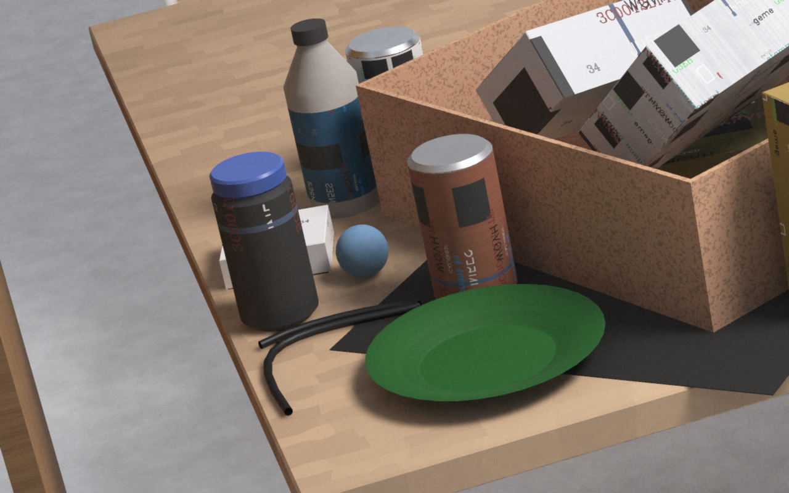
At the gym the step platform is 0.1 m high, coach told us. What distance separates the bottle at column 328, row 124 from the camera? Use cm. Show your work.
Real span ≈ 6.0 cm
Endpoints: (292, 125), (360, 111)
Span in the image = √((360 - 292)² + (125 - 111)²) = 69 px
Focal length ≈ 2420 px
Distance from the camera = focal length · real span / span in the image = 2420 · 6.0 / 69 = 210.4 cm
